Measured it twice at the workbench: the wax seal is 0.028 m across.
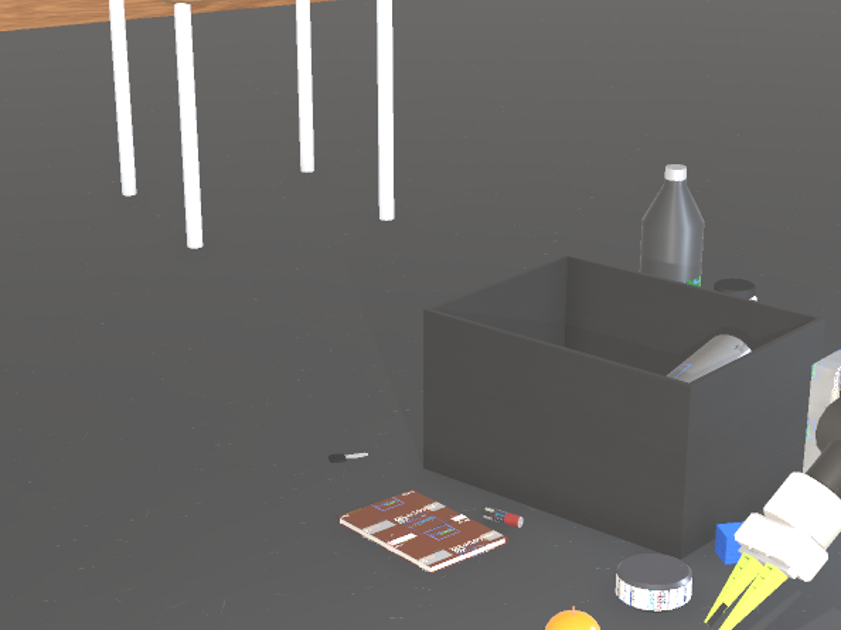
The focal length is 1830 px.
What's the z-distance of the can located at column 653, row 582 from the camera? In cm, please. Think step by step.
Real span ≈ 8.3 cm
Endpoints: (616, 583), (691, 583)
Apparent span = 691 − 616 = 75 px
Distance from the camera = focal length × real span ÷ apparent span = 1830 × 8.3 ÷ 75 = 202.5 cm
